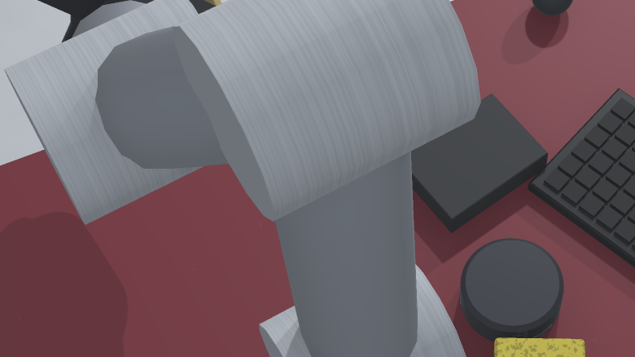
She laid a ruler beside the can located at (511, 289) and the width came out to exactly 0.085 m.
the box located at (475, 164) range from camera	1.198 m.
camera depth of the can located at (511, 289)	1.133 m.
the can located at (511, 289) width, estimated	0.085 m.
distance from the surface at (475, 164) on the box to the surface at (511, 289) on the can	0.126 m.
